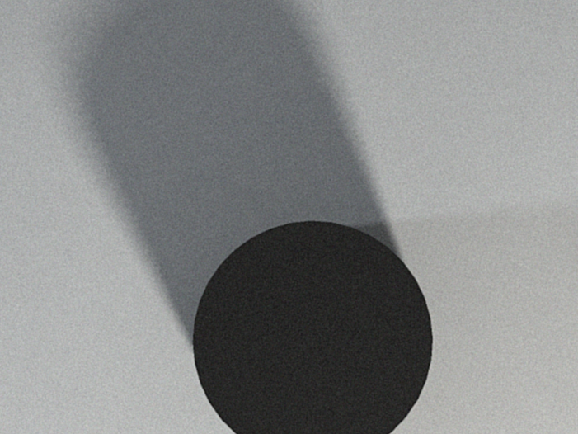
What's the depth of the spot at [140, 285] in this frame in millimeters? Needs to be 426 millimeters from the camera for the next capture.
388 millimeters.
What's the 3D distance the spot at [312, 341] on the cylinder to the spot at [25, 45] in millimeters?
My estimate is 92 millimeters.
